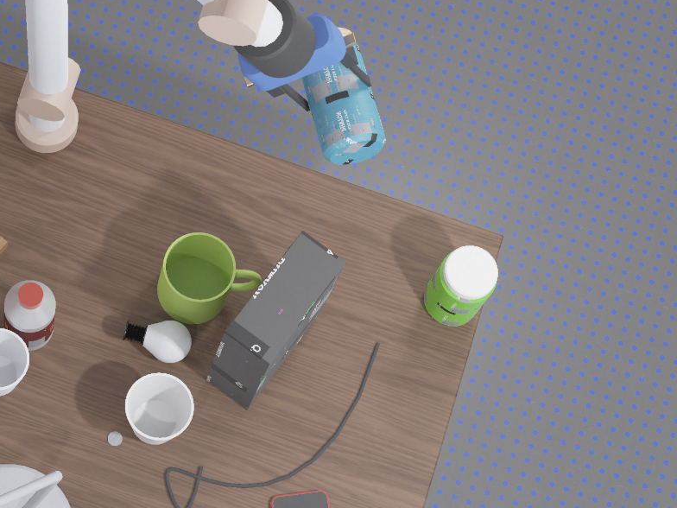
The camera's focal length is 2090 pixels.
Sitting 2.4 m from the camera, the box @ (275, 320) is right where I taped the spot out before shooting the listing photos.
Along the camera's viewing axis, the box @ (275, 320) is 2.4 m out.
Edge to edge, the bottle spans 0.06 m.
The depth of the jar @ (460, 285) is 2.54 m.
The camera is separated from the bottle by 2.48 m.
